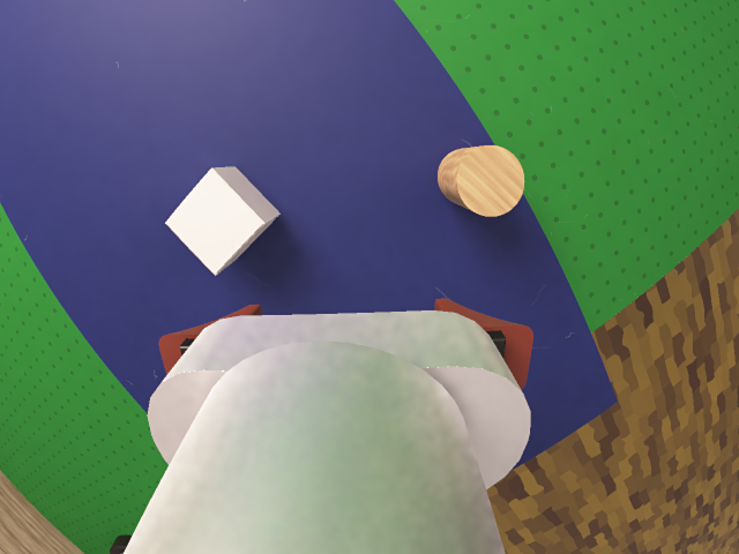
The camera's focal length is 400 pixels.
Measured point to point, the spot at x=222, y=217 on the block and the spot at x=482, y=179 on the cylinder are 139 mm apart.
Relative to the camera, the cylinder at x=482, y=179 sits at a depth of 193 mm.
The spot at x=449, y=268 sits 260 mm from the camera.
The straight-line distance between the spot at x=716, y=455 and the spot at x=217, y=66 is 2178 mm.
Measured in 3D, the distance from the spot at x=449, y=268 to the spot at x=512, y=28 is 168 mm.
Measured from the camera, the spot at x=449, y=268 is 260 mm away.
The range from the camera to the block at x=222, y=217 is 206 mm.
